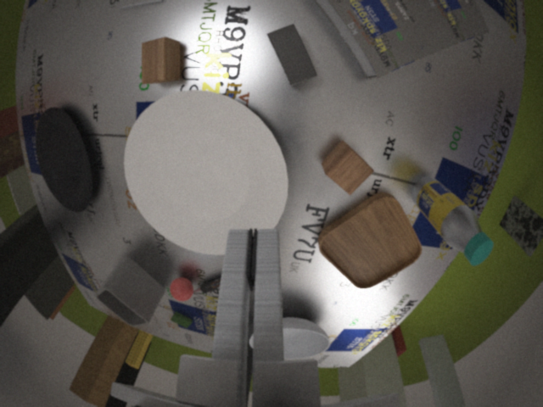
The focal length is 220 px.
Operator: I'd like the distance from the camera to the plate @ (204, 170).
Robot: 0.244 m
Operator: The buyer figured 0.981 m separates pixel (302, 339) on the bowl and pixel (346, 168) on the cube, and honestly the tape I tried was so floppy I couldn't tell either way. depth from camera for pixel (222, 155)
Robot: 0.234 m
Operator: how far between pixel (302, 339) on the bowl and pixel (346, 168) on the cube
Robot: 0.401 m
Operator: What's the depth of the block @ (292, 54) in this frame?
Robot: 0.155 m
